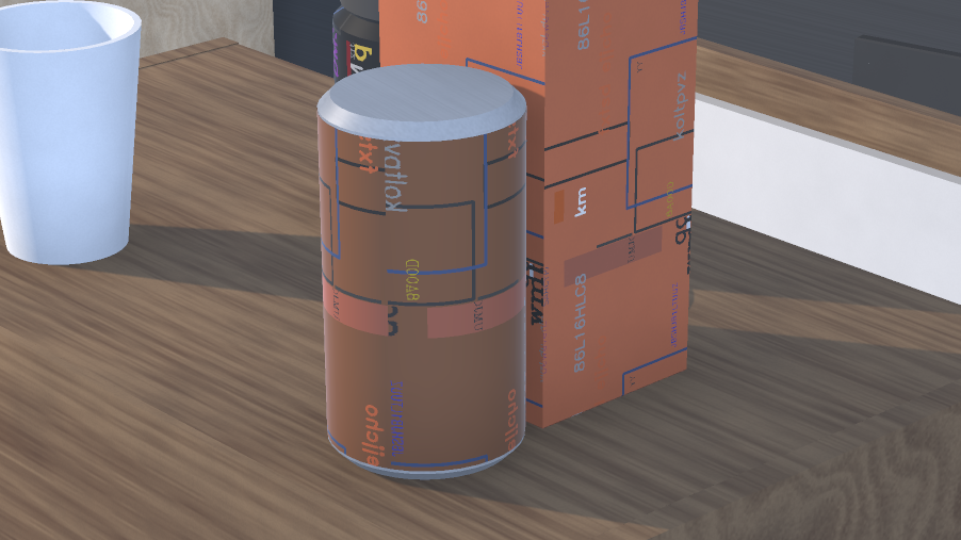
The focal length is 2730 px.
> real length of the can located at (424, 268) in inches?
5.2
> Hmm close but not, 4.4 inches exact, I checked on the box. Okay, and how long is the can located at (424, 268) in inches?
4.4
